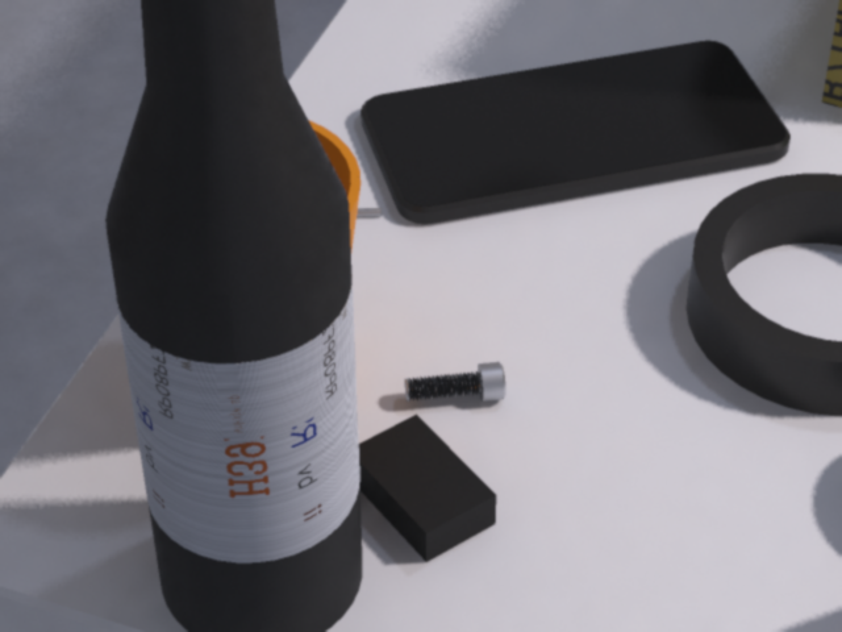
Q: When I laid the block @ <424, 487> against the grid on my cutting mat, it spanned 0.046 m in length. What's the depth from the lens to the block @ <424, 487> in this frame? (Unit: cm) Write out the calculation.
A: True size = 4.6 cm (from the question)
Edge pixels: (375, 435), (469, 538)
Size in pixels = sqrt((469 - 375)^2 + (538 - 435)^2) = 139 px
Focal length: about 1860 px
Depth = focal length * true size / size in pixels = 1860 * 4.6 / 139 = 61.6 cm
